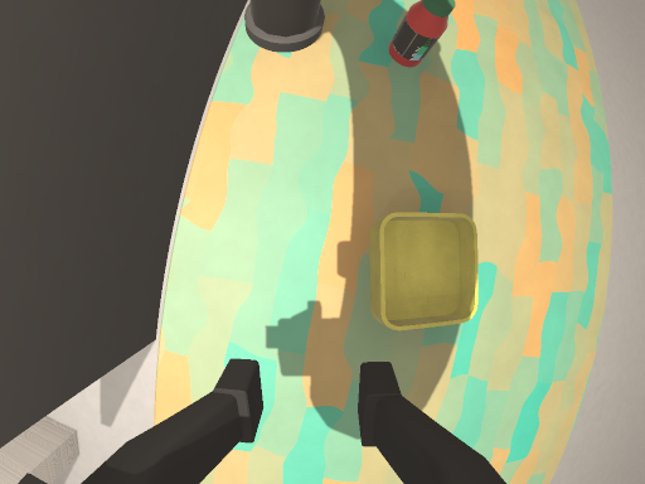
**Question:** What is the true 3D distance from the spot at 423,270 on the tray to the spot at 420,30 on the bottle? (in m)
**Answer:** 0.244 m

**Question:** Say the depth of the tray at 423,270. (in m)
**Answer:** It's roughly 0.316 m from the lens.

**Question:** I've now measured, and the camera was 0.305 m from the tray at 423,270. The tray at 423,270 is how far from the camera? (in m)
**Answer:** Depth: 0.305 m.

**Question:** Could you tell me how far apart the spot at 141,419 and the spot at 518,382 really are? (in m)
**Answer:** Straight line: 1.167 m.

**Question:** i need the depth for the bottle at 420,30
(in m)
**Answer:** The camera is 0.254 m from the bottle at 420,30.

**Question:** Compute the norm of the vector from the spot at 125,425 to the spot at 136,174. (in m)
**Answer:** It comes to 0.923 m.

